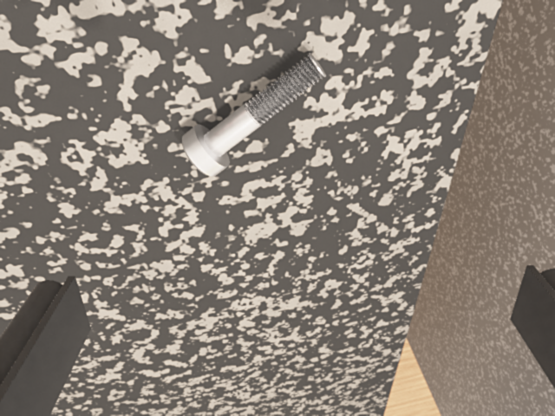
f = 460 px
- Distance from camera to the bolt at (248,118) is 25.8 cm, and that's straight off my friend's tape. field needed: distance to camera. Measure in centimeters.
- The camera is 25.8 cm from the bolt at (248,118).
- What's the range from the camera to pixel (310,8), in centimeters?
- 24.3 cm.
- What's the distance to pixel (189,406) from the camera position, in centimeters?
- Depth: 57 cm.
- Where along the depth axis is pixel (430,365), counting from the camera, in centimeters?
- 94.3 cm.
